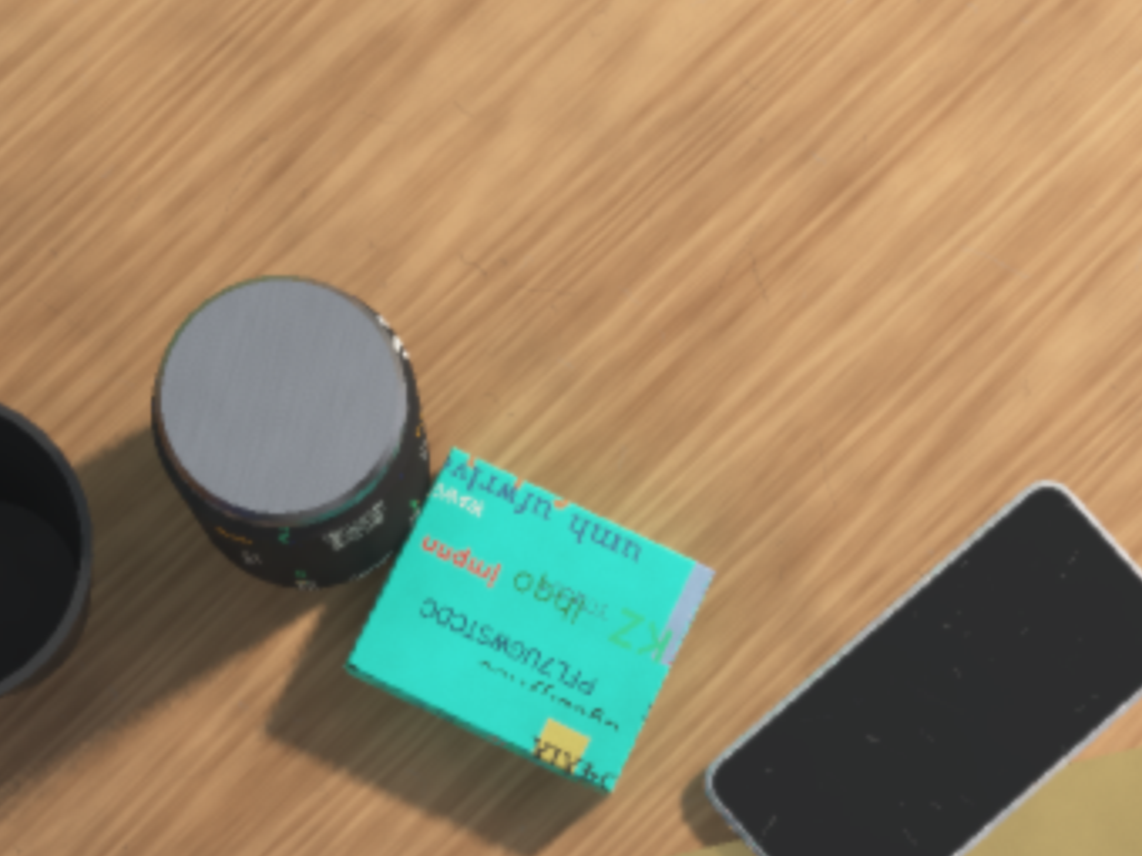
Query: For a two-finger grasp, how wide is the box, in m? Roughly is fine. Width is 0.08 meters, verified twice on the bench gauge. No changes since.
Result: The stated value is 0.08 meters.
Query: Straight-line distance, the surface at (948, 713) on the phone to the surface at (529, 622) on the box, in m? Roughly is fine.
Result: I get 0.12 meters.
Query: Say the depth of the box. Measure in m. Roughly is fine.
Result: 0.98 meters from the camera.
